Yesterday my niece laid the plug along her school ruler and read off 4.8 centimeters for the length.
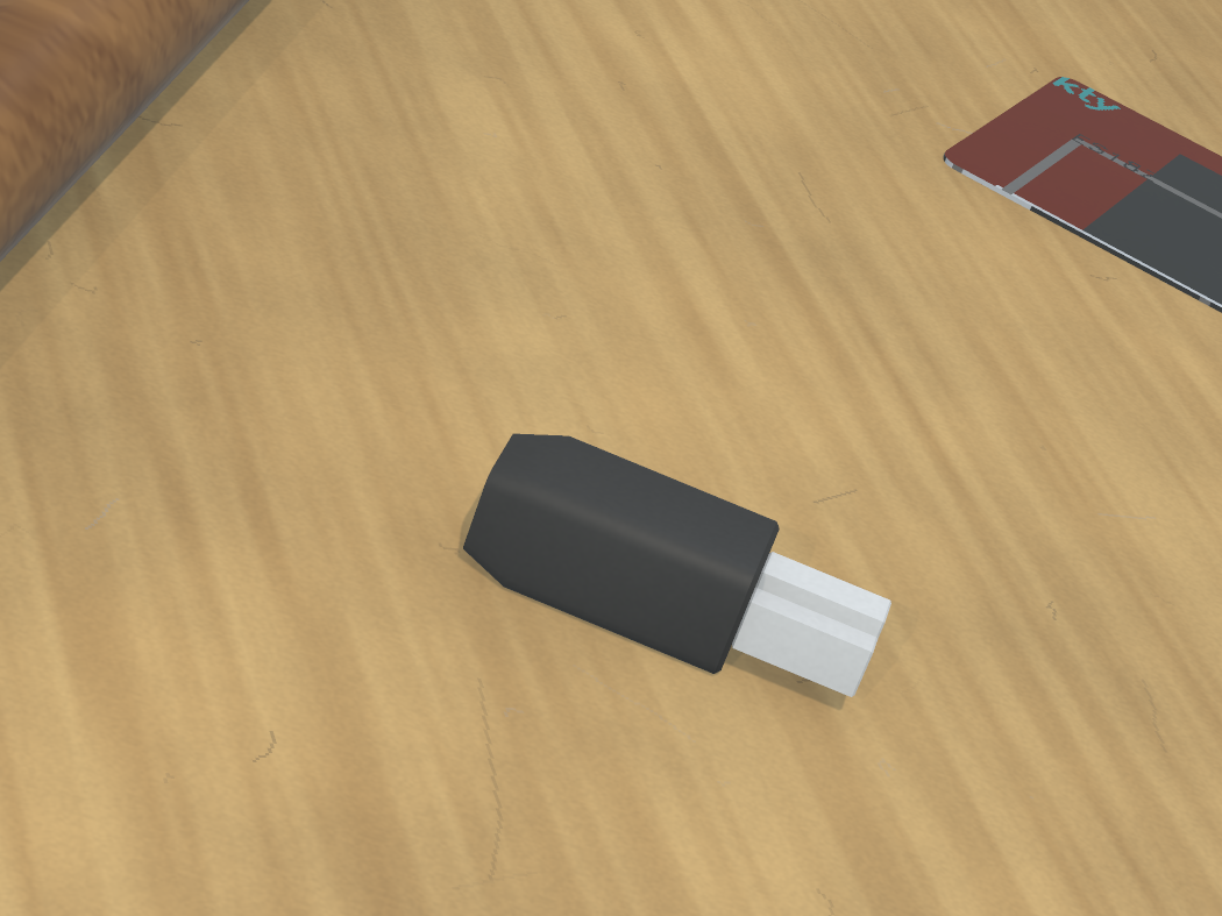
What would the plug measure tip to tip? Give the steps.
Physical size ≈ 4.8 cm (given)
There's nothing to calculate: the length is 4.8 cm.
